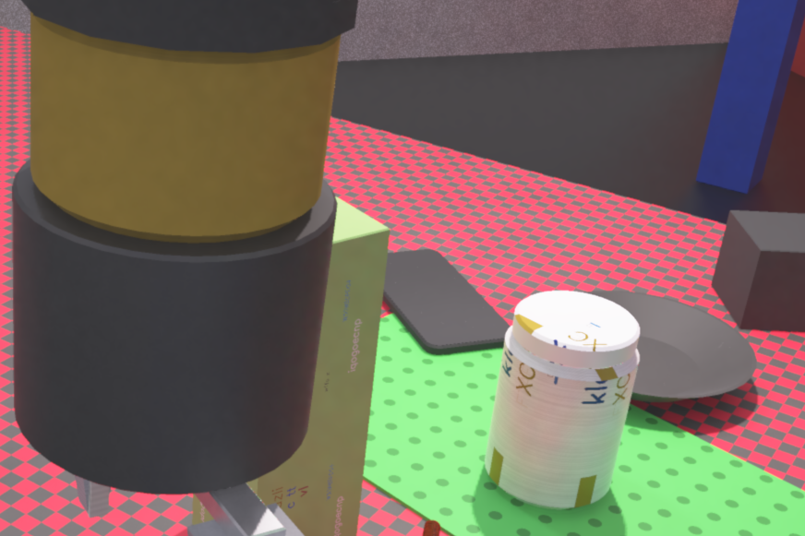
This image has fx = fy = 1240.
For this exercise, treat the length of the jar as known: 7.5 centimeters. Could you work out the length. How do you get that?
Physical size ≈ 7.5 cm (your figure)
So the length is 7.5 cm.
